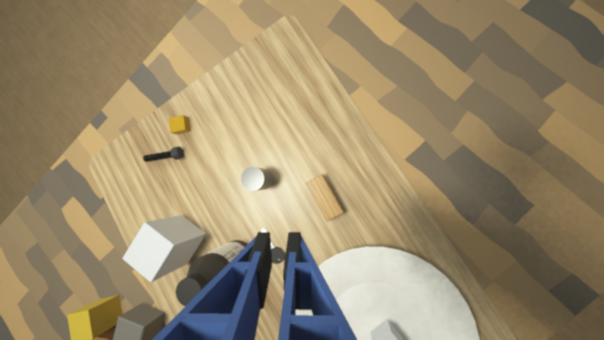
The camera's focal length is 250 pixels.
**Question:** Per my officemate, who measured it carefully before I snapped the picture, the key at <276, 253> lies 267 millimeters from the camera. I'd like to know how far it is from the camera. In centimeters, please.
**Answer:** 26.7

